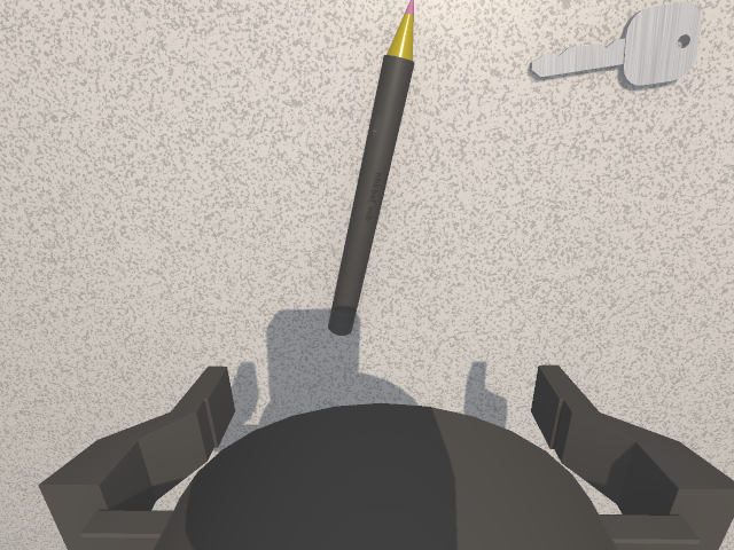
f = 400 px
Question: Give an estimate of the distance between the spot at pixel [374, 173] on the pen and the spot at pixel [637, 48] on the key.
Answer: I'd say 96 mm.

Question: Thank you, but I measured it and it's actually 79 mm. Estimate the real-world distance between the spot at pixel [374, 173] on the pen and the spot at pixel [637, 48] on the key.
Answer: According to the information above, 79 mm.

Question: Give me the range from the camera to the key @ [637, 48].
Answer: That's 109 mm.

